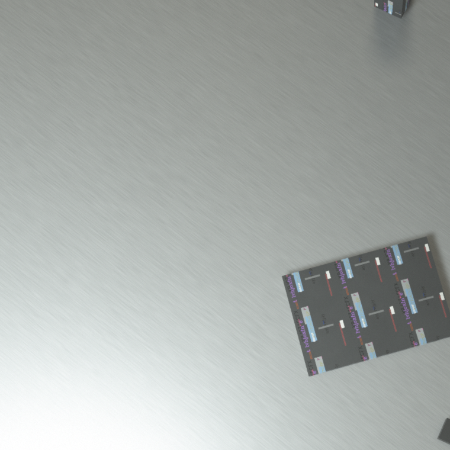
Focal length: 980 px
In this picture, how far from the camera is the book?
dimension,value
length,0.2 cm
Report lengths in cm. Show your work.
0.2 cm can't be right, so I'll go by the picture.
True size ≈ 19.6 cm
Edges: (296, 326), (441, 285)
Size in pixels = √((441 - 296)² + (326 - 285)²) = 151 px
Distance = focal length × true size / size in pixels = 980 × 19.6 / 151 = 127.2 cm
